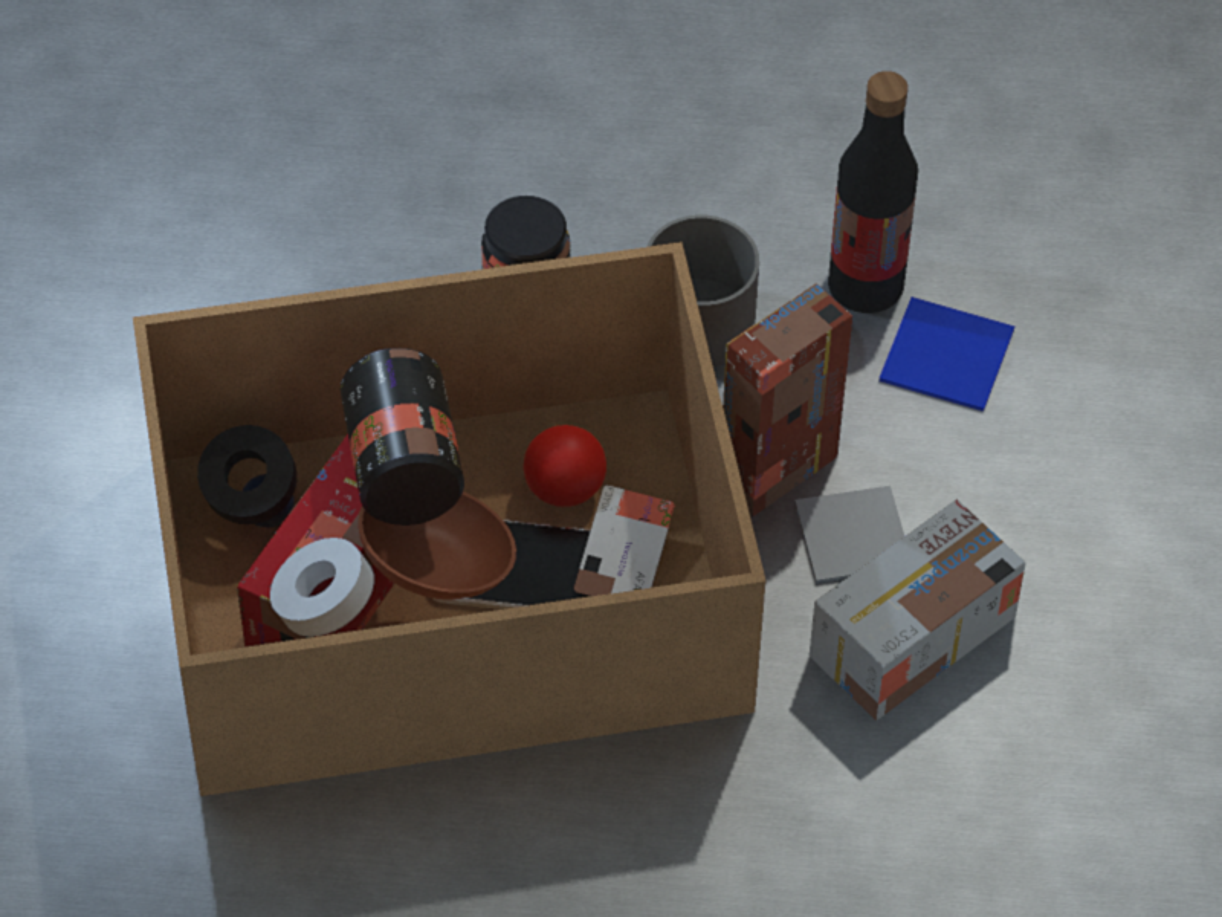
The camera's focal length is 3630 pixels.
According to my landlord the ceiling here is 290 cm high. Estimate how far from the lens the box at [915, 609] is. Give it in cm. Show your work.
Real size ~ 15.7 cm
Endpoints: (828, 673), (1004, 543)
Size in pixels = sqrt((1004 - 828)**2 + (673 - 543)**2) = 219 px
Distance from the camera = focal length * real size / size in pixels = 3630 * 15.7 / 219 = 260.2 cm
